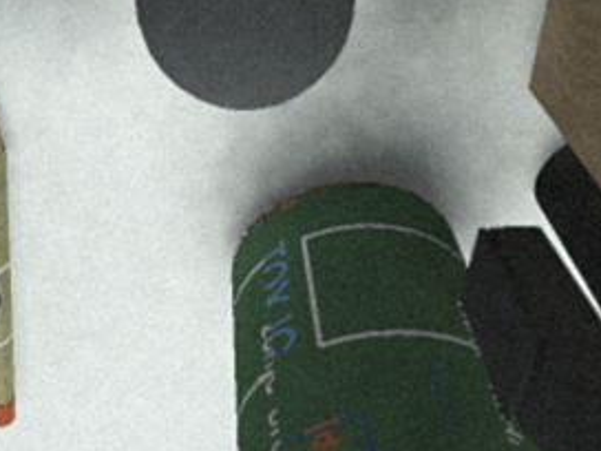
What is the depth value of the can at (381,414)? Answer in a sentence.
The distance between the lens and the can at (381,414) is 0.134m.
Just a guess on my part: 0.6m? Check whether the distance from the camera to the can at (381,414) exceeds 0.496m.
no
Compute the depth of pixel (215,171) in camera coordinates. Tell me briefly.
In camera coordinates, pixel (215,171) has a depth of 0.186m.
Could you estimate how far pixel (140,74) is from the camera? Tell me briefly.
The z-distance from the camera to pixel (140,74) is 0.165m.
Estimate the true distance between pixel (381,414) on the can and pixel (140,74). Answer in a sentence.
Measured in 3D, the distance from pixel (381,414) on the can to pixel (140,74) is 0.095m.
